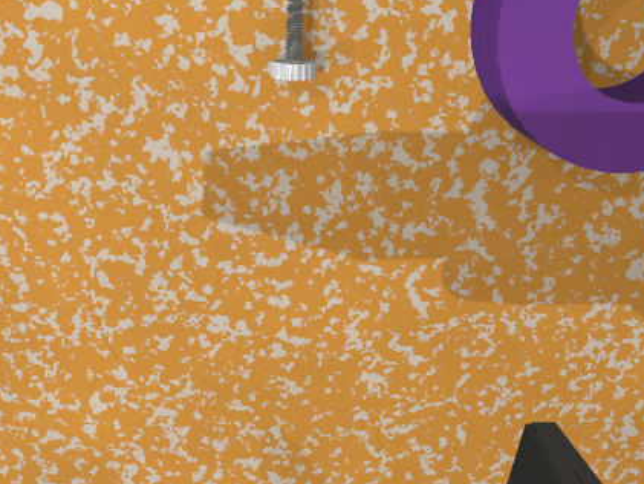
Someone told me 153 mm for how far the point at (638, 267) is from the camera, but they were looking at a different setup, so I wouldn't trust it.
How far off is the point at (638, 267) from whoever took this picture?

The camera sees the point at (638, 267) at a depth of 186 mm.

